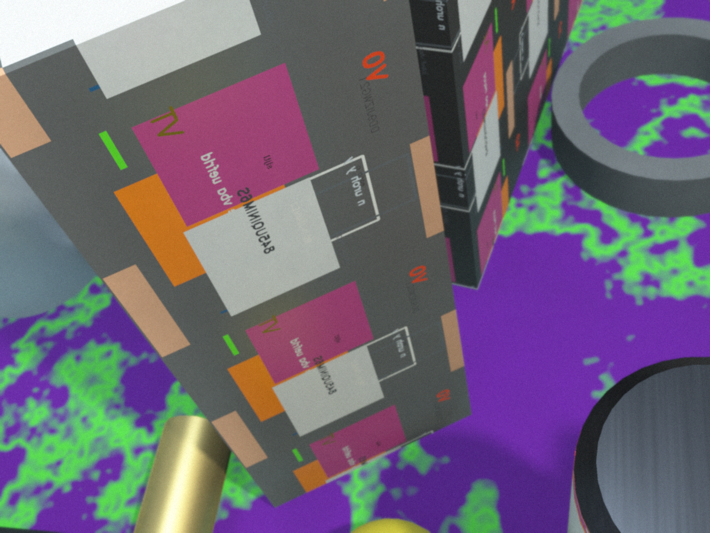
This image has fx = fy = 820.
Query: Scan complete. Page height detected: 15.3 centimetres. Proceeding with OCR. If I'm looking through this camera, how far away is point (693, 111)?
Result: 37.7 centimetres
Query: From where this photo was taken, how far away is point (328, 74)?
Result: 16.5 centimetres
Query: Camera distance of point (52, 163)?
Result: 15.5 centimetres
